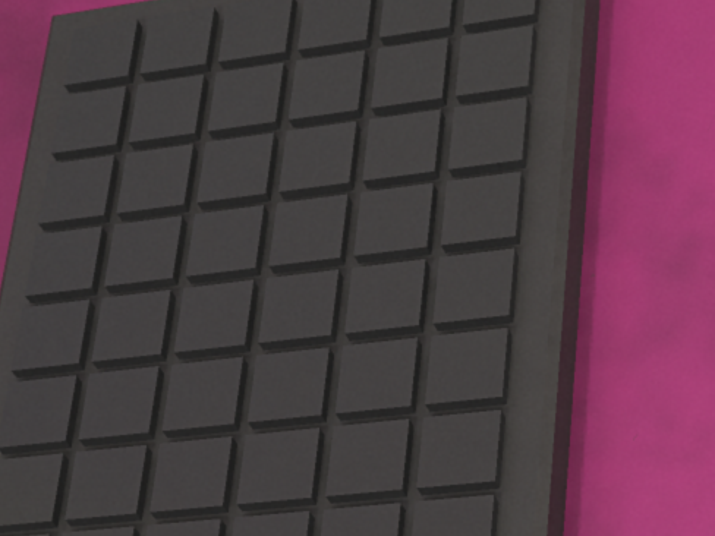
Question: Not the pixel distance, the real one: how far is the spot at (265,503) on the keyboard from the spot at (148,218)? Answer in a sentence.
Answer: The direct distance between the spot at (265,503) on the keyboard and the spot at (148,218) works out to 3.3 inches.

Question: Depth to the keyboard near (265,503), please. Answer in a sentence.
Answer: Measured from the camera, the keyboard near (265,503) is 22.8 inches away.

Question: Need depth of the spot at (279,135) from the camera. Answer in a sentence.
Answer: The spot at (279,135) has a depth from the camera of 25 inches.

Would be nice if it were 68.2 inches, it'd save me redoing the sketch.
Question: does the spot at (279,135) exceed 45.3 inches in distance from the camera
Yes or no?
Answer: no

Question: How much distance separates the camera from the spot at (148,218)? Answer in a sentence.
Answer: The camera is separated from the spot at (148,218) by 25 inches.

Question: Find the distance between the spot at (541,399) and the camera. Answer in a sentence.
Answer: The depth at the spot at (541,399) is 22.6 inches.

